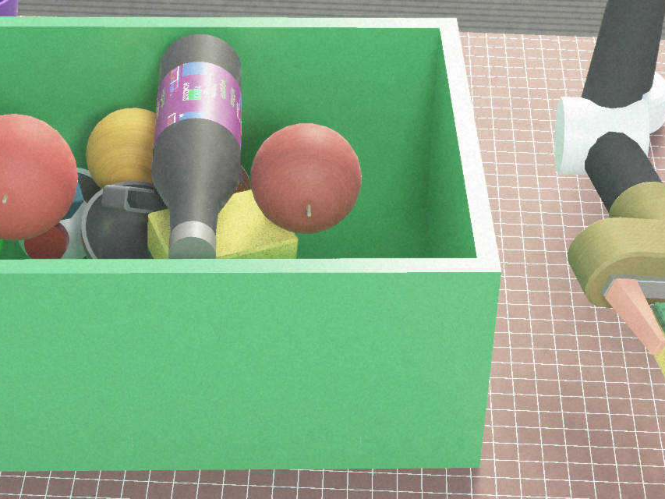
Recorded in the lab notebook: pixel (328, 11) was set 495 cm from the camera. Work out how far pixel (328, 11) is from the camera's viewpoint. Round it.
495 cm
